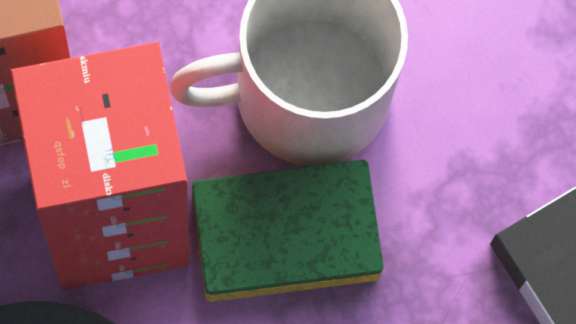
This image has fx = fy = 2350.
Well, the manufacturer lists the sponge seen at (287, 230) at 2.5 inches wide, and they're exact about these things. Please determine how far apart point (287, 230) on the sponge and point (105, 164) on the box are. 7.7 inches
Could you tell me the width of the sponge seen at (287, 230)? 2.5 inches
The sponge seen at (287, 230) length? 3.7 inches
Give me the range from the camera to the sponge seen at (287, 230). 47.9 inches
